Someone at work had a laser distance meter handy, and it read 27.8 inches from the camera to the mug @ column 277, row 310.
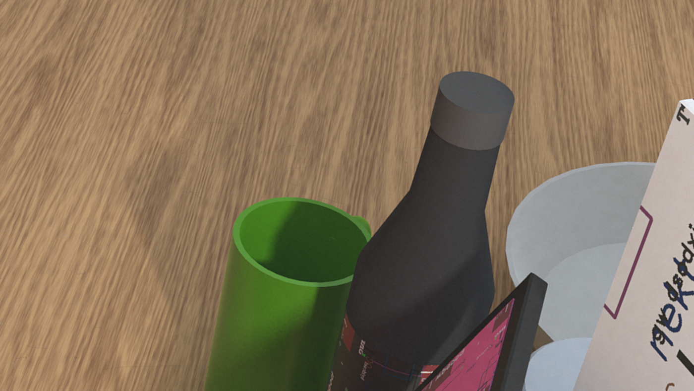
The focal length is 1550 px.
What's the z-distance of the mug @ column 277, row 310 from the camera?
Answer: 27.8 inches
